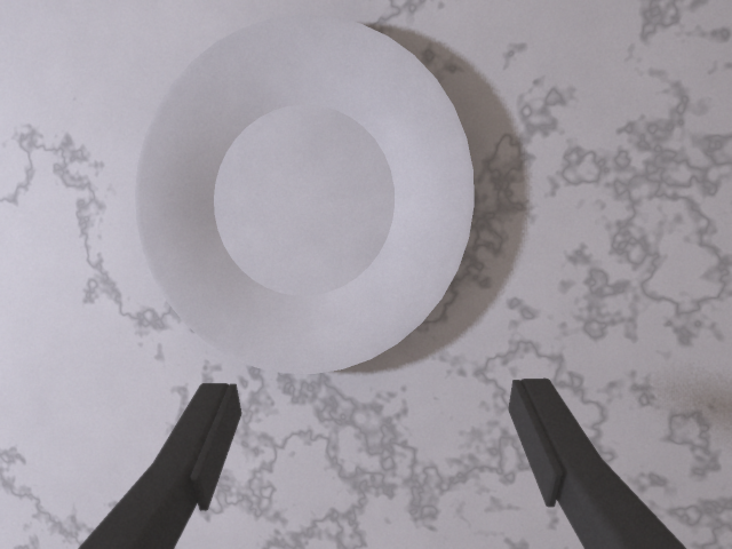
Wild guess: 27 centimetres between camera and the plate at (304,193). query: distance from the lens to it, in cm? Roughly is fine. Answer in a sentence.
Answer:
It's about 23 centimetres away.
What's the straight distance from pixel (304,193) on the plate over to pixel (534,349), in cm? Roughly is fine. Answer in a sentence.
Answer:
It's about 13 centimetres.
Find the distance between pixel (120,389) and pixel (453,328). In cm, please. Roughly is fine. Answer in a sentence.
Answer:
I'd say 19 centimetres.
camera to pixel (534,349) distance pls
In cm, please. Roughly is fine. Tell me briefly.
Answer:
Estimated at 21 centimetres.
